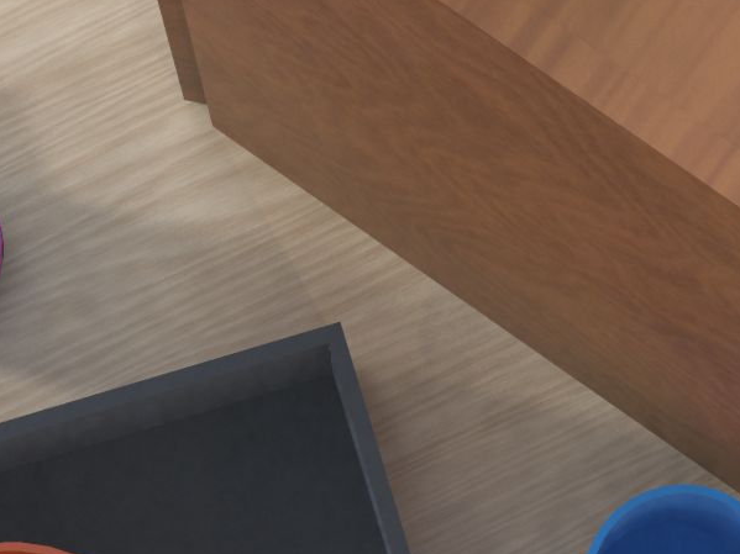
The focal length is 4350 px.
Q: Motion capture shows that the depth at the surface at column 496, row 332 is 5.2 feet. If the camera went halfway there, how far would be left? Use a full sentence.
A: It works out to 2.6 feet.
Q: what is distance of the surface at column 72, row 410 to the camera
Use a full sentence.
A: Measured from the camera, the surface at column 72, row 410 is 4.9 feet away.
